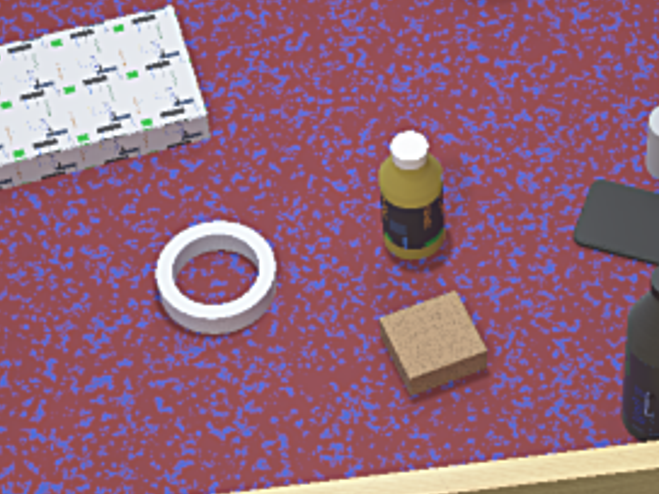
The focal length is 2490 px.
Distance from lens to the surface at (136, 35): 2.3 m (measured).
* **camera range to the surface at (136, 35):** 2.3 m
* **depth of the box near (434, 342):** 2.1 m
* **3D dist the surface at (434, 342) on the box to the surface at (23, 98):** 0.5 m
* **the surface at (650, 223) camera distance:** 2.2 m
